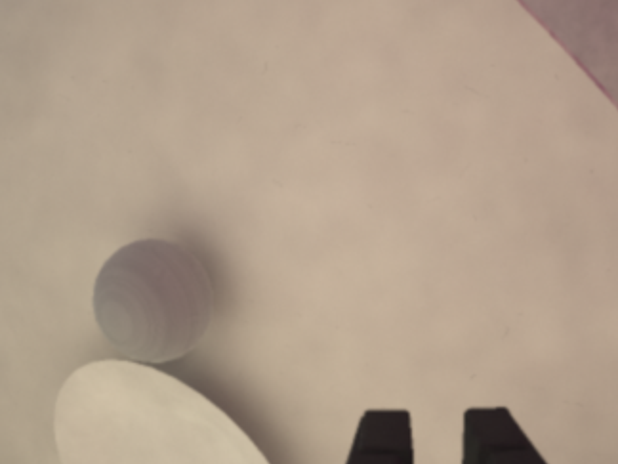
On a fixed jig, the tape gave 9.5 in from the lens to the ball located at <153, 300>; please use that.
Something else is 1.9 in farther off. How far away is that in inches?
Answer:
11.4 in
